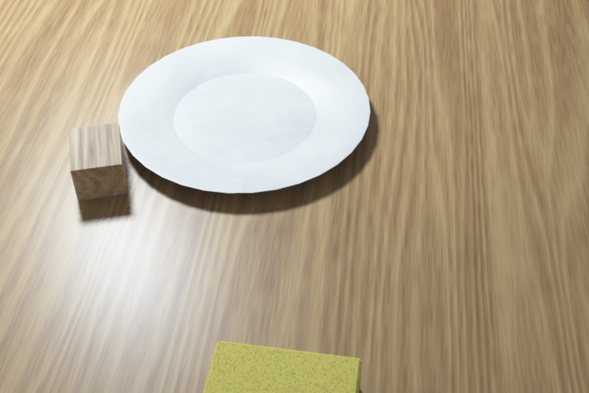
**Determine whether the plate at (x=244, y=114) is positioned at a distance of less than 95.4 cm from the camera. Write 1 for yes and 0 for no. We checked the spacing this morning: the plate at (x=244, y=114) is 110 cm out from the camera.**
0

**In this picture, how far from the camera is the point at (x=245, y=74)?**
116.4 cm

